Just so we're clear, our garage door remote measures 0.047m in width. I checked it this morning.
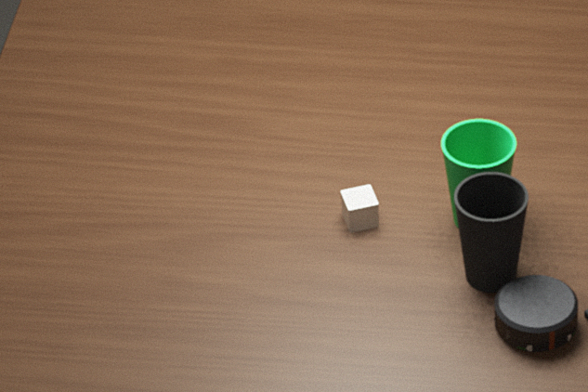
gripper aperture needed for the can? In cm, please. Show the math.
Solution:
Distance from the camera ~ 247.5 cm
Endpoints: (494, 313), (577, 313)
Apparent span = 577 - 494 = 83 px
Focal length ~ 2450 px
Real span = distance from the camera * apparent span / focal length = 247.5 * 83 / 2450 = 8.4 cm
